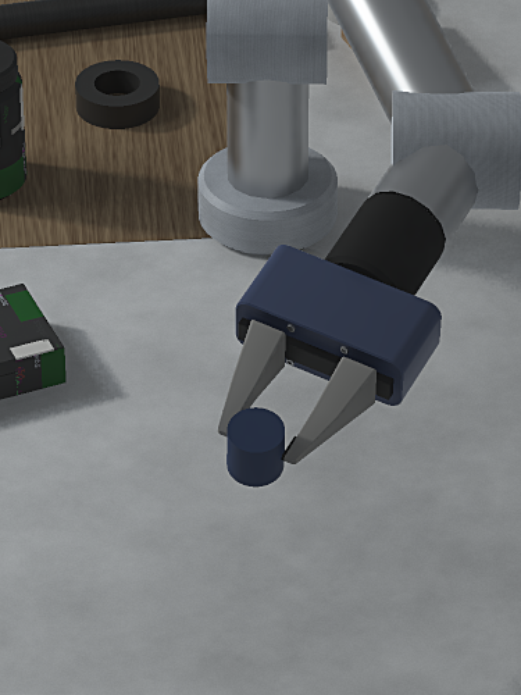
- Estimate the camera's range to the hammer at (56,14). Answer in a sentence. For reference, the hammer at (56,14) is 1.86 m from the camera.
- The camera sees the hammer at (56,14) at a depth of 1.86 m.
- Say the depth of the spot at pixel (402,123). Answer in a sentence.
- The camera sees the spot at pixel (402,123) at a depth of 1.54 m.
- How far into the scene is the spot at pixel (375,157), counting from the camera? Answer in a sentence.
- The spot at pixel (375,157) has a depth from the camera of 1.78 m.
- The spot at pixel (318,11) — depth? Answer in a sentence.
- The distance between the lens and the spot at pixel (318,11) is 1.65 m.
